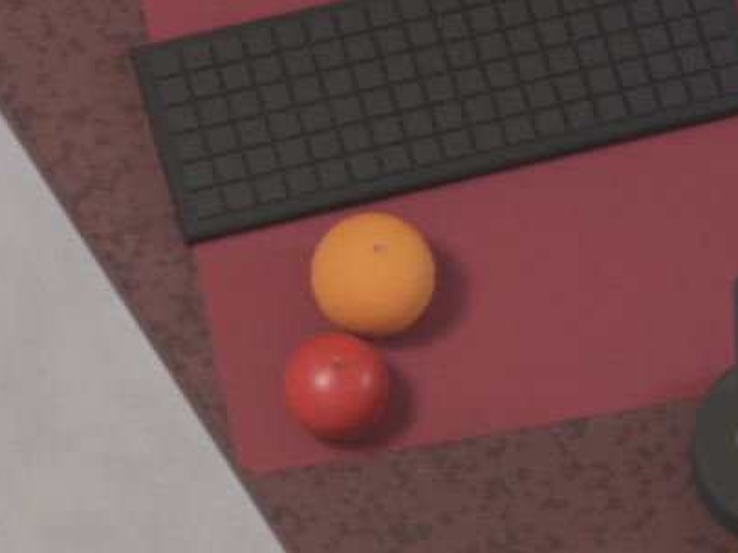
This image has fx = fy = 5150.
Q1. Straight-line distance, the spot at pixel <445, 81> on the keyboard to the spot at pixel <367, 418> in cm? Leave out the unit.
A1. 23

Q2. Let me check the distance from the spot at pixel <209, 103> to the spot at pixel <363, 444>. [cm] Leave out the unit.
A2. 23

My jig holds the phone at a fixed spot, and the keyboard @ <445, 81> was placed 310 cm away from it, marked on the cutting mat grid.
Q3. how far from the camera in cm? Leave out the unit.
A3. 310

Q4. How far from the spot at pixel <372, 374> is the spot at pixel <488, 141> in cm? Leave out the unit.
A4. 18

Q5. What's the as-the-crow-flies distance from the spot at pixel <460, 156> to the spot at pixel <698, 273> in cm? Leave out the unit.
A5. 16

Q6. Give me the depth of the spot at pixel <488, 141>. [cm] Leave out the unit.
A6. 308

